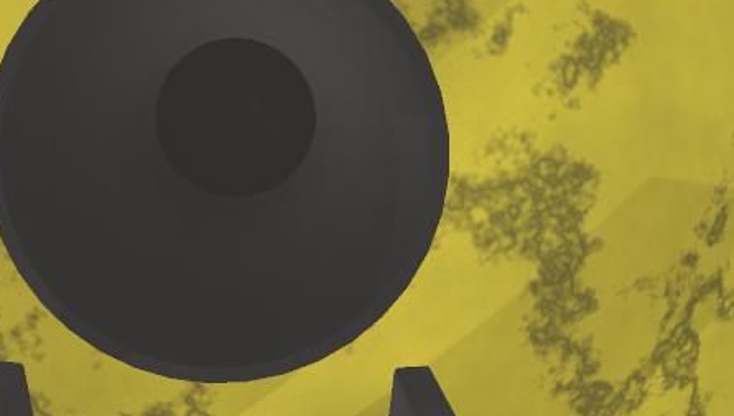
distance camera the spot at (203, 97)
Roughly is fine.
Approximately 15 cm.

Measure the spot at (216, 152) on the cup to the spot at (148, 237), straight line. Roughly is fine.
Approximately 4 cm.

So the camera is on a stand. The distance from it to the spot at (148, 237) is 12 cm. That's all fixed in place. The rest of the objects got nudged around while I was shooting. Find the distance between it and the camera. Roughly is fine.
12 cm.

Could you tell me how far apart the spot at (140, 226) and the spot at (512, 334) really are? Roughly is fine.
Approximately 13 cm.

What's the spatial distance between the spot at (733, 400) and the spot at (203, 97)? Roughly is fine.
Approximately 25 cm.

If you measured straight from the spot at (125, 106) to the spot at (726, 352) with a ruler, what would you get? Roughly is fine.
Approximately 25 cm.

